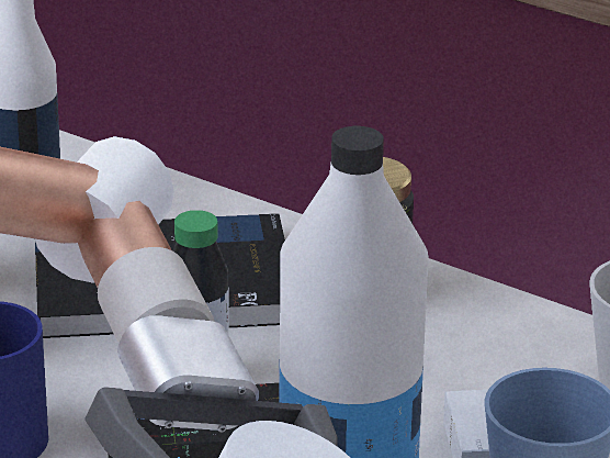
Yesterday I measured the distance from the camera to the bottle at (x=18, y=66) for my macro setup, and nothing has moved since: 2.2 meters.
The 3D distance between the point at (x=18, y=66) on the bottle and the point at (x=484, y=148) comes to 2 meters.
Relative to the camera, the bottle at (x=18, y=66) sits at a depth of 2.2 meters.
